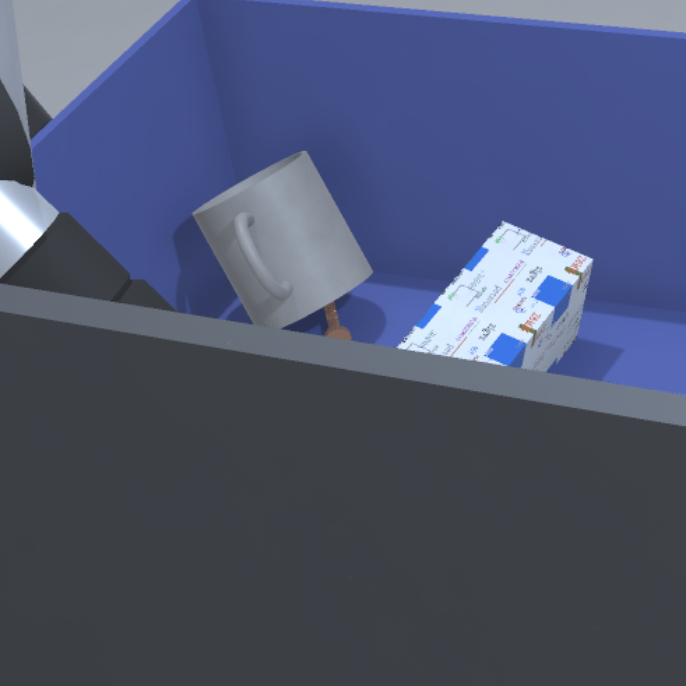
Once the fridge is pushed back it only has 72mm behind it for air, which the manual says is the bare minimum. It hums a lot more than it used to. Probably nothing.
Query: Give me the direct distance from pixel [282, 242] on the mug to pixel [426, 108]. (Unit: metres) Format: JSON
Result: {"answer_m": 0.14}
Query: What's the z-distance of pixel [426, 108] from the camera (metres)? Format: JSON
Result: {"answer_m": 2.39}
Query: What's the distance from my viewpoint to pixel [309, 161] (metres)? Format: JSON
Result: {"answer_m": 2.41}
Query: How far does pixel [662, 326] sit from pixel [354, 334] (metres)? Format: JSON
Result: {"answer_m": 0.22}
